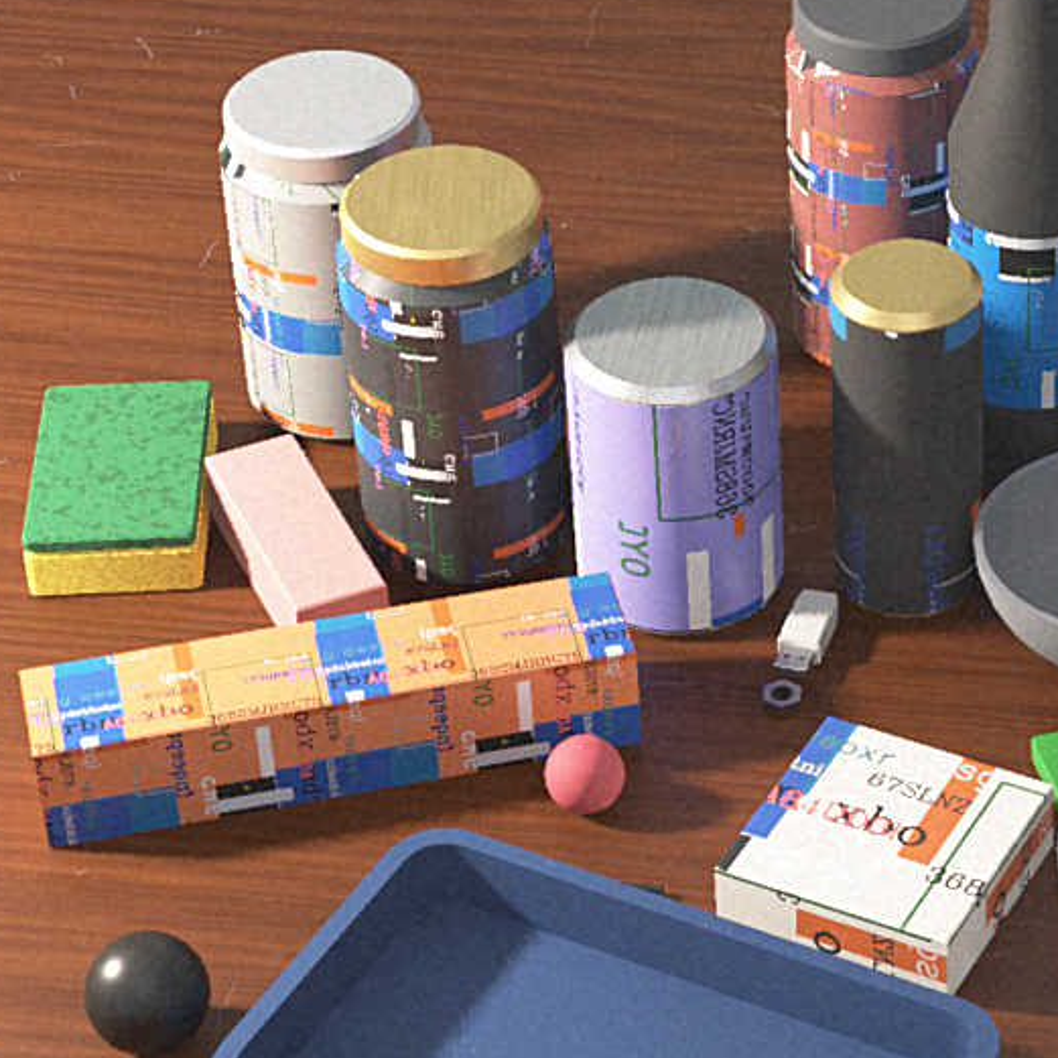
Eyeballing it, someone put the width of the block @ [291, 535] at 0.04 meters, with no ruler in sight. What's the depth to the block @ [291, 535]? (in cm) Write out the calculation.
Physical span ≈ 4.0 cm
Edges: (241, 566), (338, 509)
Span in the image = √((338 − 241)² + (566 − 509)²) = 113 px
Focal length ≈ 4340 px
Depth = focal length × physical span / span in the image = 4340 × 4.0 / 113 = 153.6 cm
